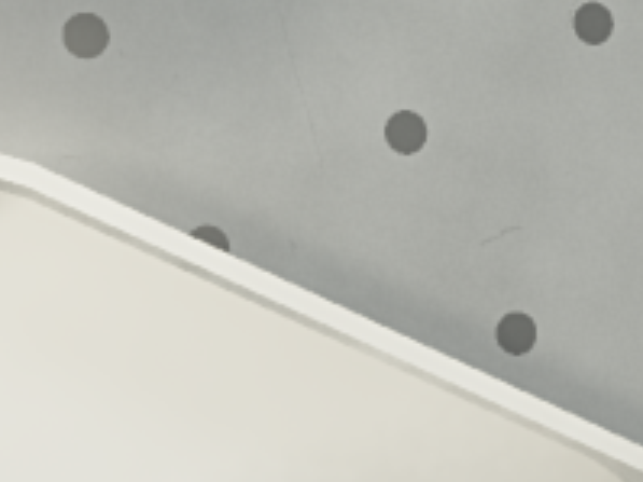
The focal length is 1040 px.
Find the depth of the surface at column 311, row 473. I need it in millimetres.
179
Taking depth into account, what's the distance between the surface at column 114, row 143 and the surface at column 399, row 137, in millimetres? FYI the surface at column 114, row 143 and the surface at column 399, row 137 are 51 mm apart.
51
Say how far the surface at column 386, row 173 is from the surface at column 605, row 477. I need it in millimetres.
68
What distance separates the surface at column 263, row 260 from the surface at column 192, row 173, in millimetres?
20
